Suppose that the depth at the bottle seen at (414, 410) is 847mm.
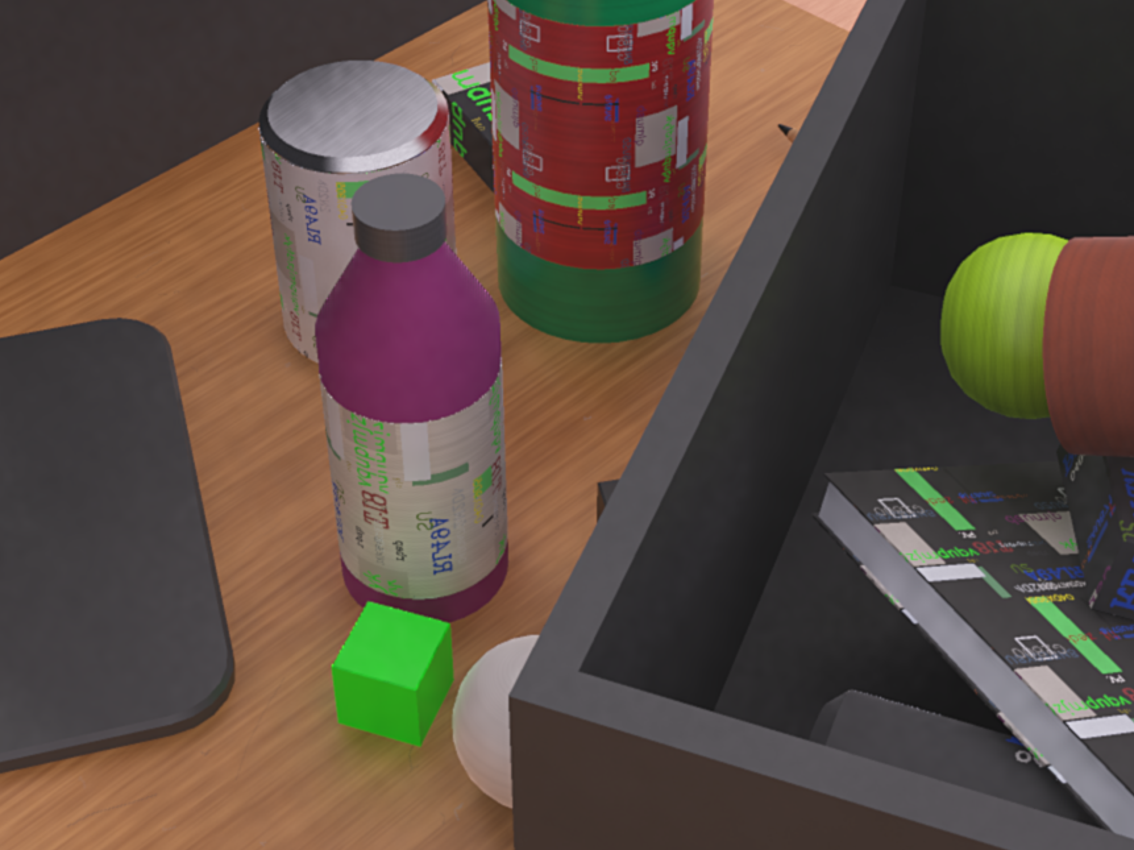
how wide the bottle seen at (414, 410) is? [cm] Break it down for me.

Distance from the camera = 84.7 cm, as given
Opposite edges: (323, 402), (502, 394)
Span in the image = √((502 - 323)² + (402 - 394)²) = 179 px
Focal length ≈ 2030 px
True span = distance from the camera · span in the image / focal length = 84.7 · 179 / 2030 = 7.5 cm
